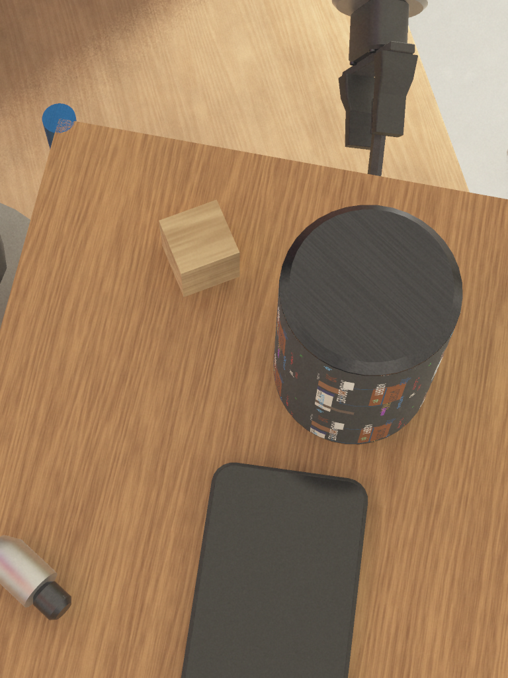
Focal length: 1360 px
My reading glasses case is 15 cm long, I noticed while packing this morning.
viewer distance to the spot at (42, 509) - 62.2 cm
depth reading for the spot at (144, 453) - 63.1 cm
